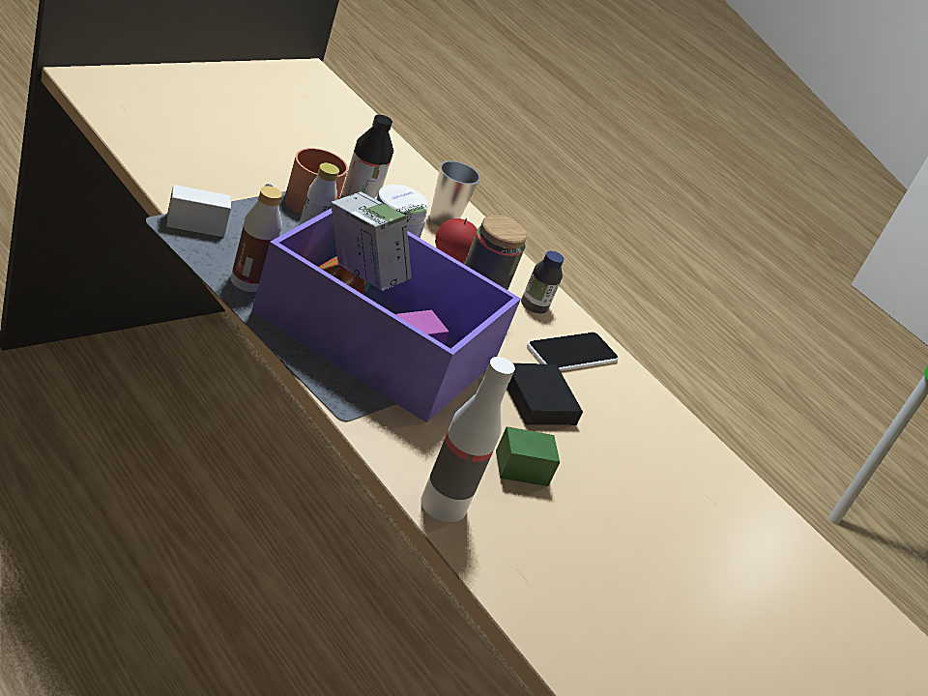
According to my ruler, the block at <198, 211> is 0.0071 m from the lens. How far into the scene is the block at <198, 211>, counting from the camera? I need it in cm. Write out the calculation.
0.0071 m can't be right, so I'll go by the picture.
True span: about 8.6 cm
Edges: (169, 205), (228, 216)
Span in the image = sqrt((228 - 169)^2 + (216 - 205)^2) = 60 px
Focal length: about 1250 px
Distance from the camera = focal length * true span / span in the image = 1250 * 8.6 / 60 = 179.2 cm
